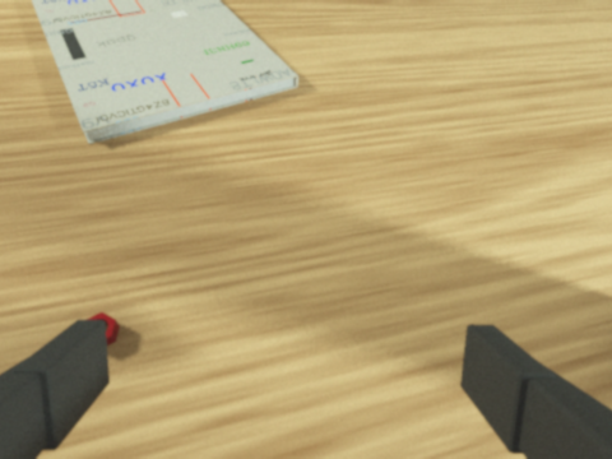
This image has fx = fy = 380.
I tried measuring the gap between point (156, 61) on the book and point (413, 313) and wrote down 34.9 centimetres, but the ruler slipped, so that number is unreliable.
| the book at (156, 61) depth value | 28.2 centimetres. |
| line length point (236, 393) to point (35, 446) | 8 centimetres. |
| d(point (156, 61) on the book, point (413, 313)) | 25.3 centimetres. |
